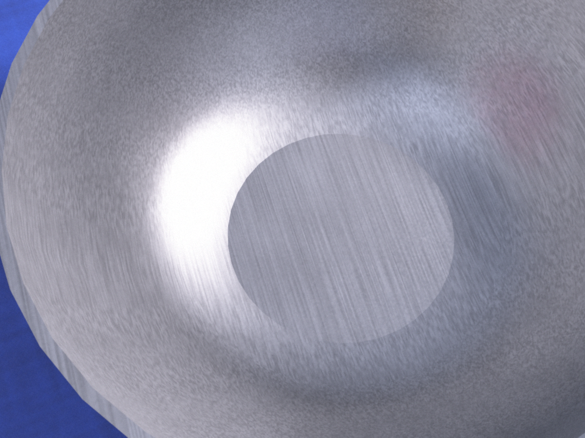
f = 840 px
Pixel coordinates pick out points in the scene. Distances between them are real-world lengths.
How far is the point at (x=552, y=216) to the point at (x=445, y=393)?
6 centimeters
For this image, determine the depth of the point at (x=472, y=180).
25.6 centimeters
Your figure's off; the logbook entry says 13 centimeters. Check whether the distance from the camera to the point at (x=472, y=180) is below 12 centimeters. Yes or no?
no
